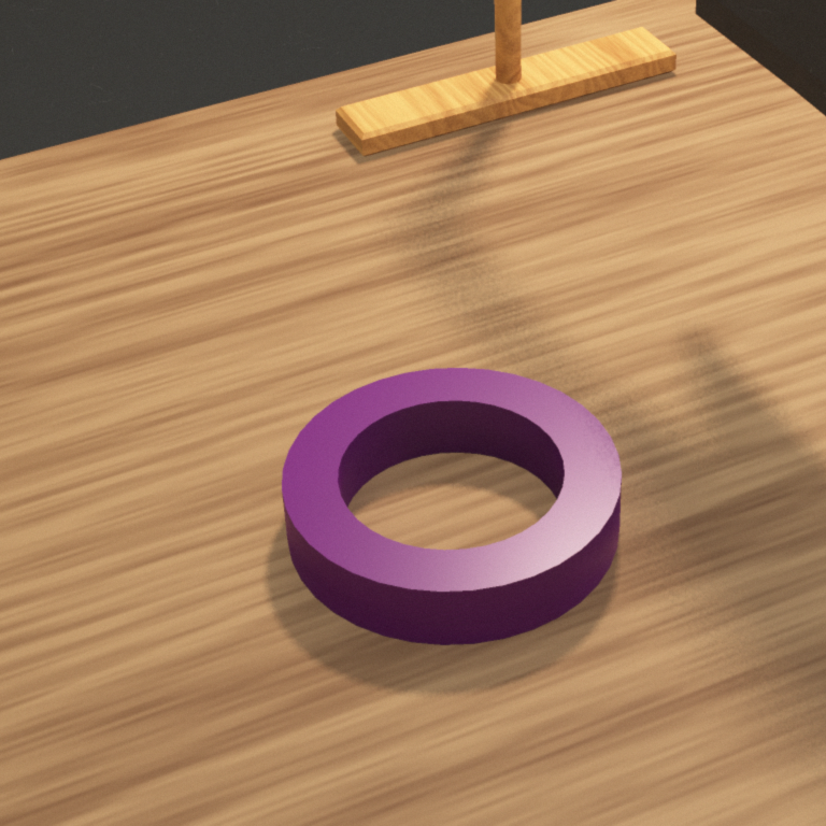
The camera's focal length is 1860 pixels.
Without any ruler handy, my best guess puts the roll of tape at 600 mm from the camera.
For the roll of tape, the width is 110 mm.
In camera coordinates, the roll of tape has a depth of 584 mm.
